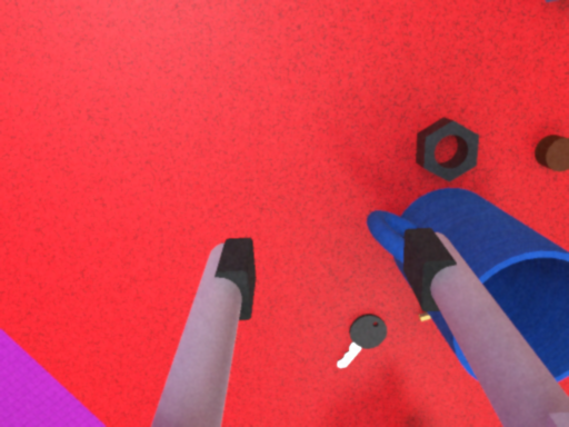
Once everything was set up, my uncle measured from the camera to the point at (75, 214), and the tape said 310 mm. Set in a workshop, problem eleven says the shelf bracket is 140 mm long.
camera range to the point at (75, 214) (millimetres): 310
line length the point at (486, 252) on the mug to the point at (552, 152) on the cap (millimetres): 115
